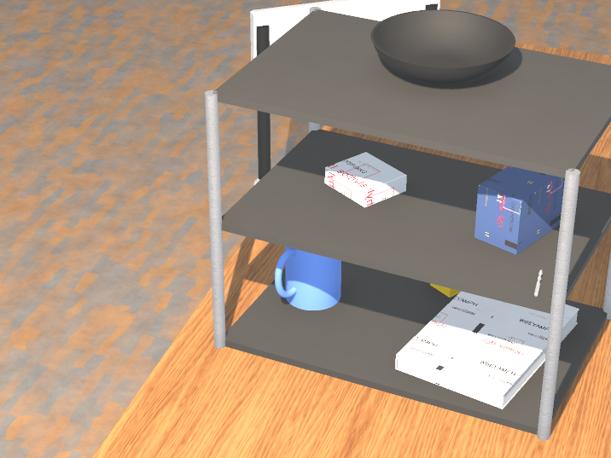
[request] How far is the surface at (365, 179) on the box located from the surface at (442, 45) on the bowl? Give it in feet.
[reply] They're about 0.7 feet apart.
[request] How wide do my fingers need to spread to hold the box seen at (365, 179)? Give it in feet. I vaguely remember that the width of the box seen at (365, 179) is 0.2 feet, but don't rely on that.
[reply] 0.3 feet wide.
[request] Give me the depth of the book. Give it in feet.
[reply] 6.5 feet, roughly.
